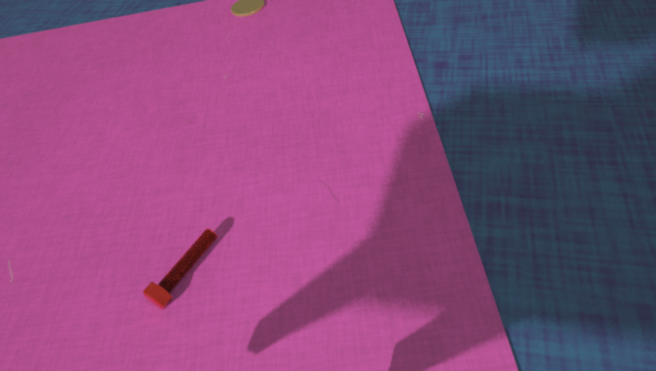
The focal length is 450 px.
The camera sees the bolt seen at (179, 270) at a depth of 170 mm.
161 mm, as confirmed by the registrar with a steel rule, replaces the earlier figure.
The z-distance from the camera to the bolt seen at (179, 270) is 161 mm.
